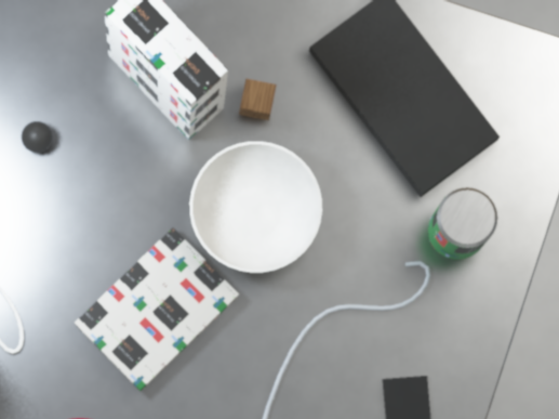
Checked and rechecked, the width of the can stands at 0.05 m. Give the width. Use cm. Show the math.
Actual size = 5.0 cm (your figure)
So the width is 5.0 cm.
